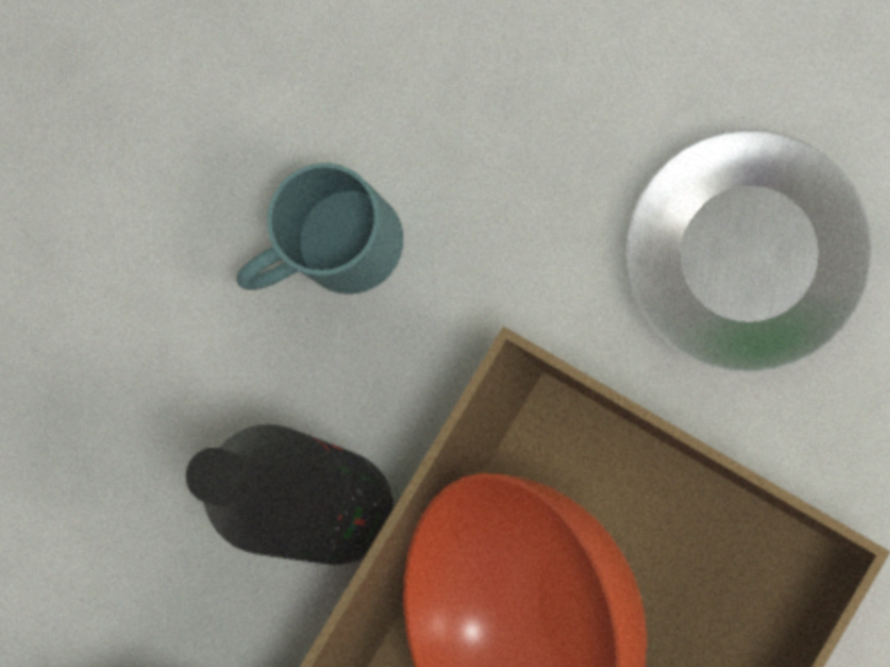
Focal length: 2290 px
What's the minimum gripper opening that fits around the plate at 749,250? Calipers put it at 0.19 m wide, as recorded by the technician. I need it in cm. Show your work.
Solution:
Real size = 19.0 cm (as stated)
There's nothing to calculate: the width is 19.0 cm.
